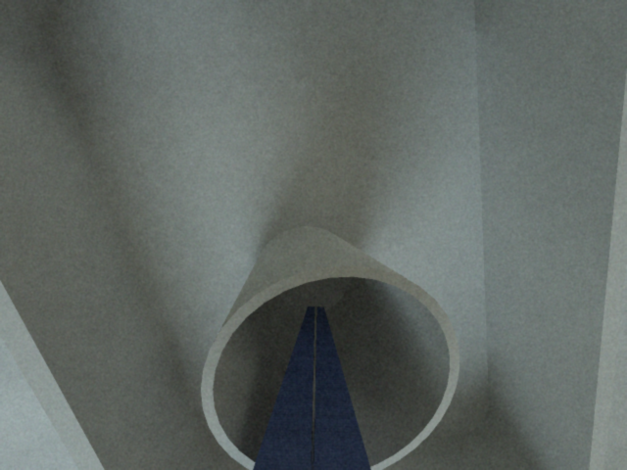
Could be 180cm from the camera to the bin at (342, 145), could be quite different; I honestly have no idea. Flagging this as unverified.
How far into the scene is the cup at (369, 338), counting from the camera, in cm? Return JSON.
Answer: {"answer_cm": 13.6}
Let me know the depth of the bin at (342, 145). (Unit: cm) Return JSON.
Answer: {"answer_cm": 14.9}
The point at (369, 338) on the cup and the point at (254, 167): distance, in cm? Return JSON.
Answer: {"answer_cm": 9.1}
